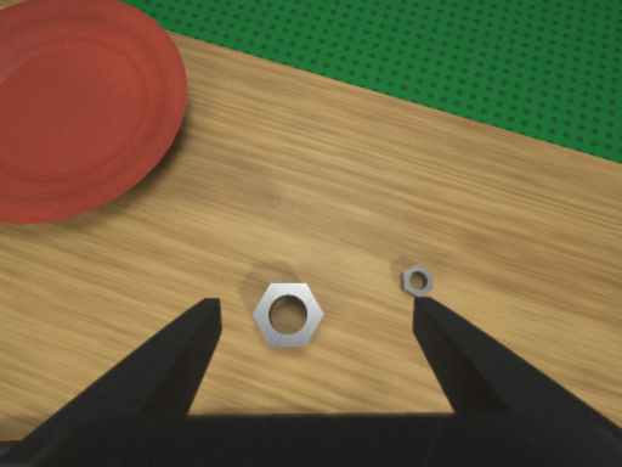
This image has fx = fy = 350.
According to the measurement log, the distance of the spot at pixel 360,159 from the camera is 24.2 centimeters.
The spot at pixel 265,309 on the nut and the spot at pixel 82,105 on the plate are 19.5 centimeters apart.
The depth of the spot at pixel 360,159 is 24.2 centimeters.
